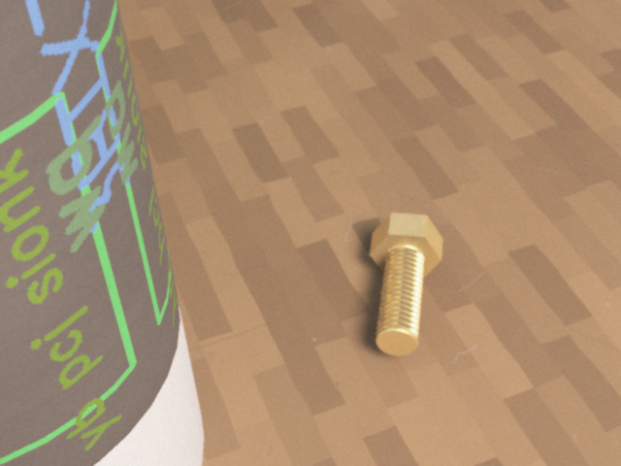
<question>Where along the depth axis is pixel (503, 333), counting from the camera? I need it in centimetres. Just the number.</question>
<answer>22.3</answer>
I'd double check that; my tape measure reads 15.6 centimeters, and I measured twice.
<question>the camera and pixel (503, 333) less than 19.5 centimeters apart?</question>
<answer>Yes</answer>
